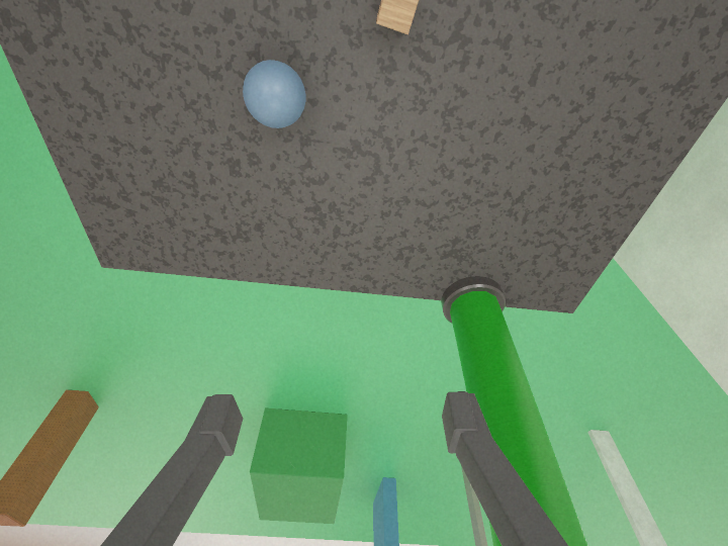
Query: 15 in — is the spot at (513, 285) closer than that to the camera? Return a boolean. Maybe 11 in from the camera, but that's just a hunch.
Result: False
